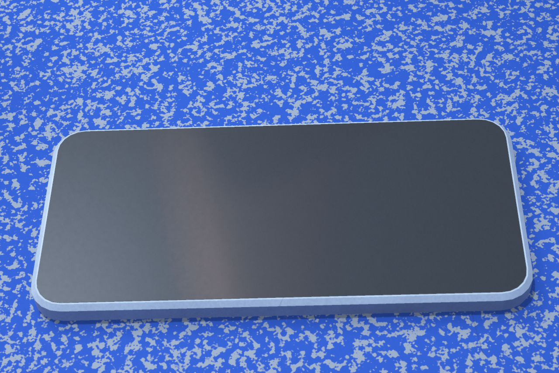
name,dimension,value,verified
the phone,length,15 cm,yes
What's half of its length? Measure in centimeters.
7.5
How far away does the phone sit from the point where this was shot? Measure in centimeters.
37.1
